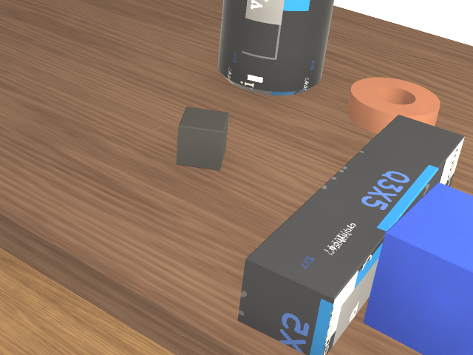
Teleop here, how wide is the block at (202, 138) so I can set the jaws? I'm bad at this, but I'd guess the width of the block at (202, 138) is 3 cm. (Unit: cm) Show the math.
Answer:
Depth ~ 46.5 cm
Edge pixels: (178, 135), (225, 141)
Apparent span = sqrt((225 - 178)**2 + (141 - 135)**2) = 47 px
Focal length ~ 720 px
Actual span = depth * apparent span / focal length = 46.5 * 47 / 720 = 3.0 cm
